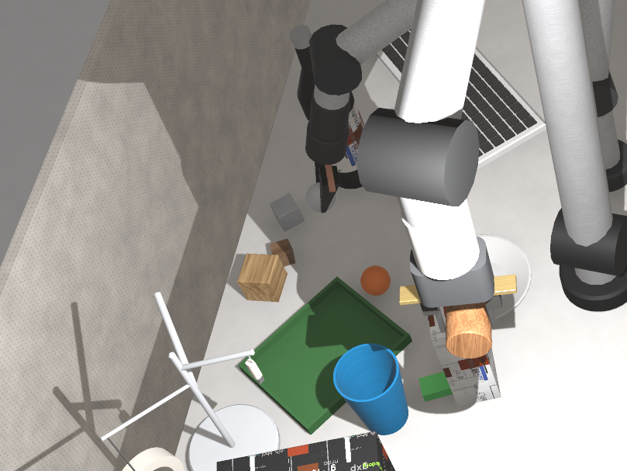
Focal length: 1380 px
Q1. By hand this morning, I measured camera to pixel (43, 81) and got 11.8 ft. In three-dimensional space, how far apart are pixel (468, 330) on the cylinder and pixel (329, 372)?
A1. 1.7 ft

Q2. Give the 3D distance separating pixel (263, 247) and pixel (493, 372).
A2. 1.5 ft

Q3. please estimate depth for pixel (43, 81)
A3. 11.8 ft

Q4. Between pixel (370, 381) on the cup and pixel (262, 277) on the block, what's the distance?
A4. 0.8 ft

